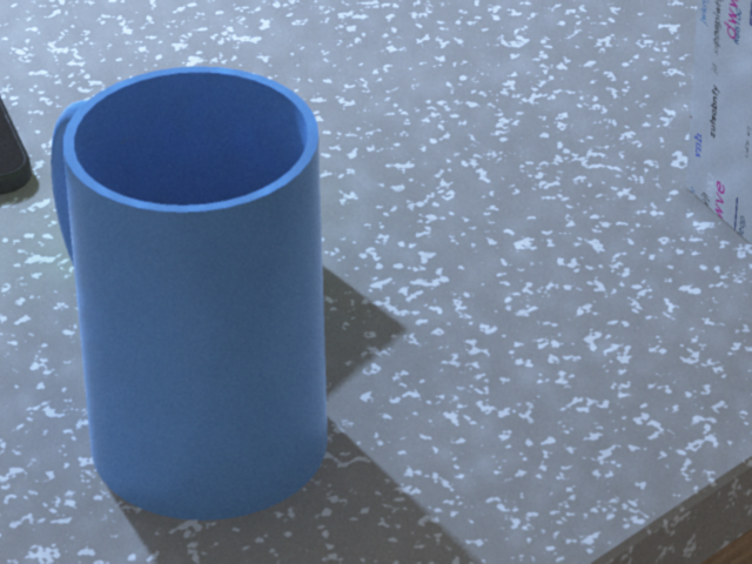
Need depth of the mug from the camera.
82.5 cm
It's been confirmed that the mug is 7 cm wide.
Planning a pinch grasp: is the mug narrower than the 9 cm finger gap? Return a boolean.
true
